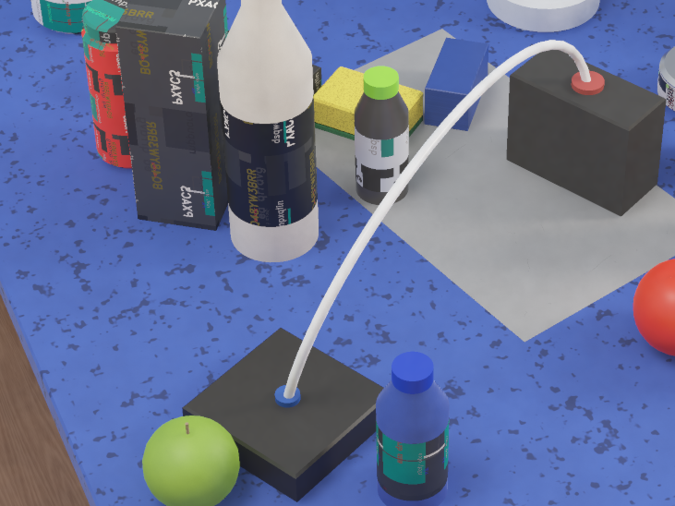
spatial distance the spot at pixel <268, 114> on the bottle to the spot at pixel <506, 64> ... 0.6 feet
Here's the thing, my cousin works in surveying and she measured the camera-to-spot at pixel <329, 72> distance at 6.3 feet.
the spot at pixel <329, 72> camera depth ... 6.3 feet
